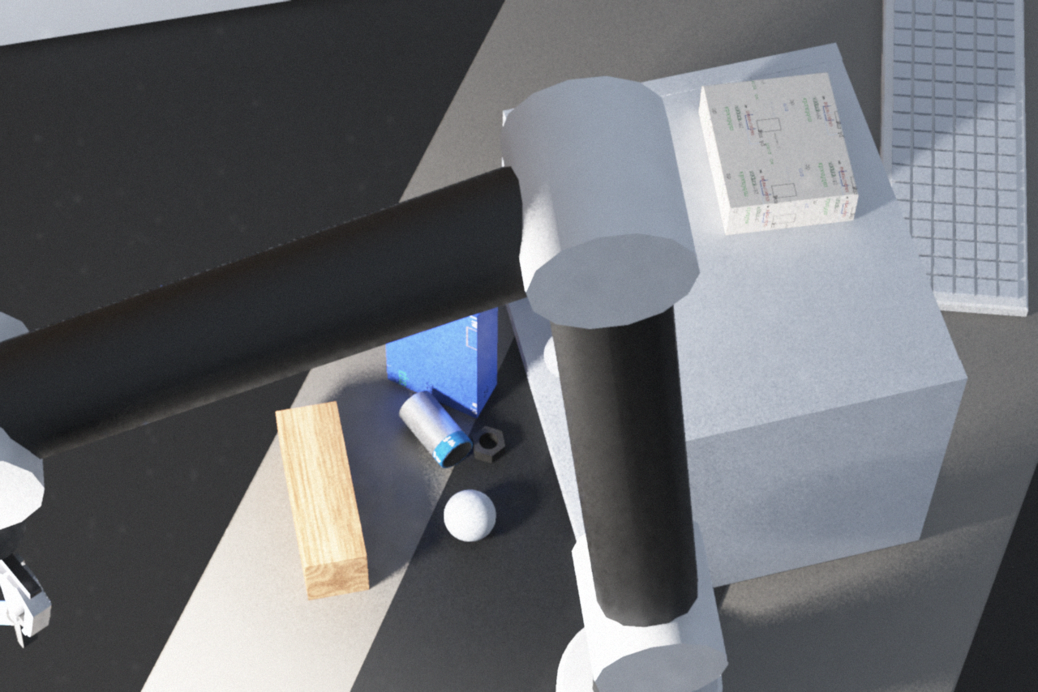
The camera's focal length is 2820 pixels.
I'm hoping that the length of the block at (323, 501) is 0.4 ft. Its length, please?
~0.5 ft

